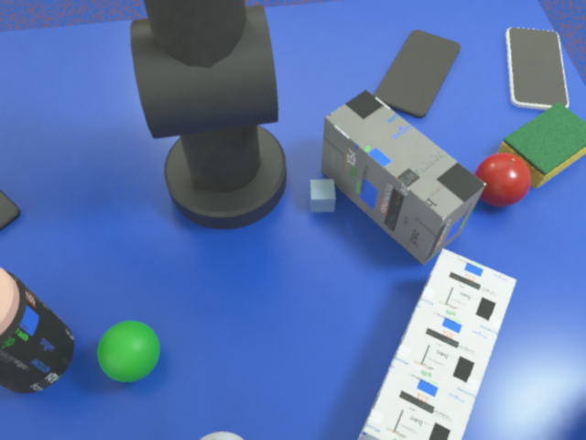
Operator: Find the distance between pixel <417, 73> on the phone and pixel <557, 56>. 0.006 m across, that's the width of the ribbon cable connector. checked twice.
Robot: 0.197 m
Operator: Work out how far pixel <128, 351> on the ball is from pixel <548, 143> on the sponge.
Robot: 0.514 m
